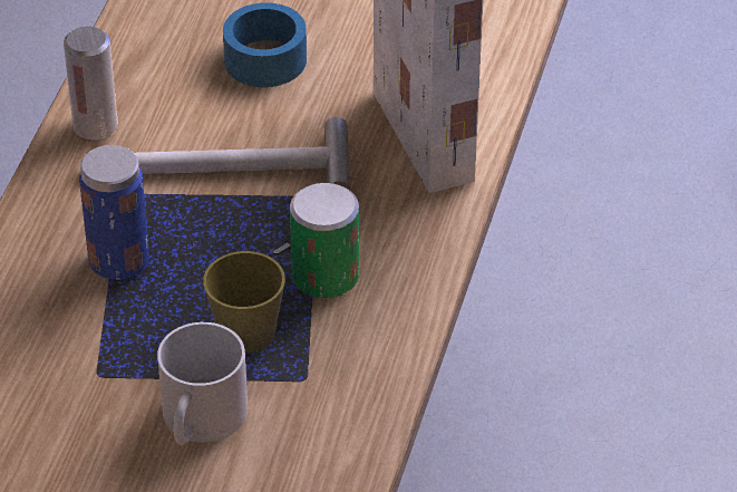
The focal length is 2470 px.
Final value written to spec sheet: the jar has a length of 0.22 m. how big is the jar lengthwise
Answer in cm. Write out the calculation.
Real size ≈ 22.0 cm (given)
There's nothing to calculate: the length is 22.0 cm.
